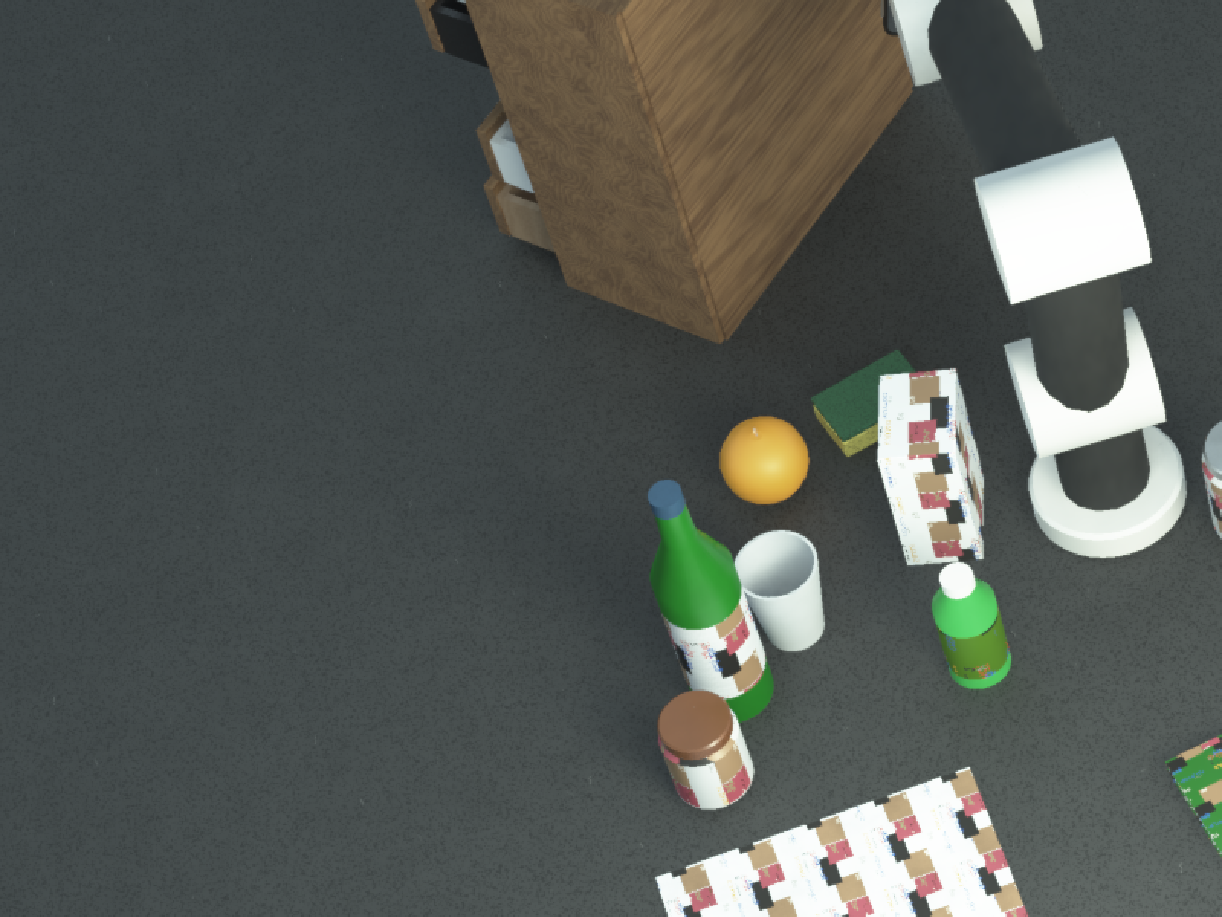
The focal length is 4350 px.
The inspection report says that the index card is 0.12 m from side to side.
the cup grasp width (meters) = 0.07
